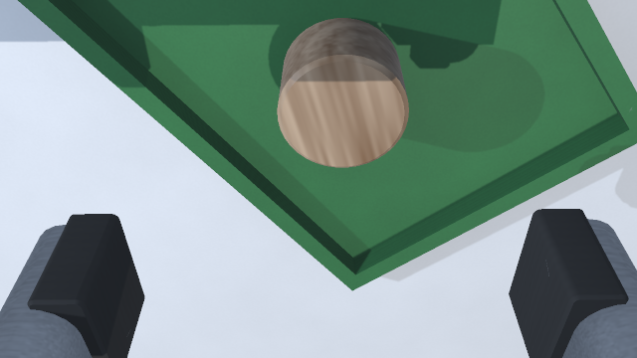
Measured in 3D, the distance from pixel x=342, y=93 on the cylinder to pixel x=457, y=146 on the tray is 2.2 inches.
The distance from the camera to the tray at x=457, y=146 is 7.2 inches.
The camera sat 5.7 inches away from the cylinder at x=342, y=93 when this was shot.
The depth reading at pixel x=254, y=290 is 9.2 inches.
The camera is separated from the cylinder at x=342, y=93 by 5.7 inches.
